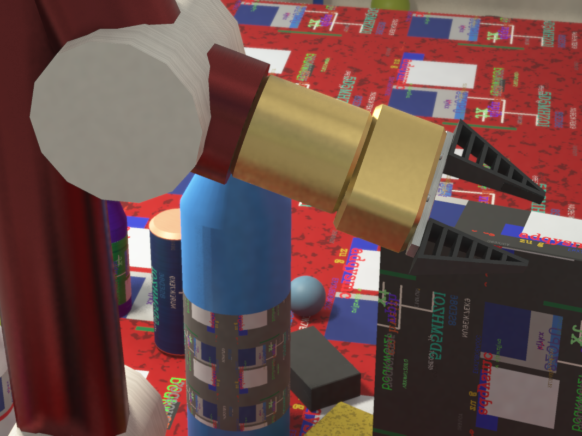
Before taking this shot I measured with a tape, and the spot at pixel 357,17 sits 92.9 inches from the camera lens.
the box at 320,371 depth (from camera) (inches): 57.6
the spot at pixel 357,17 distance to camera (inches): 92.9
